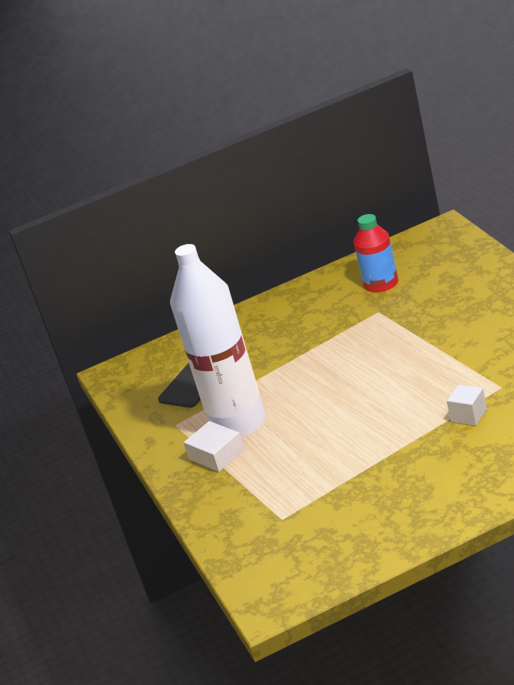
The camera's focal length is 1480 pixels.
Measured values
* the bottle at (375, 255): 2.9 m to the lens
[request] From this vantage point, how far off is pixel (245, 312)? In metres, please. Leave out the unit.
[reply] 3
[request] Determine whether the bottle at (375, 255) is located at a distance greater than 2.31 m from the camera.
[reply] yes
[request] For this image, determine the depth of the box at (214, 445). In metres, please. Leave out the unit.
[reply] 2.58
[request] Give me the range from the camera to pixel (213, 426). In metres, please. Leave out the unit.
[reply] 2.63
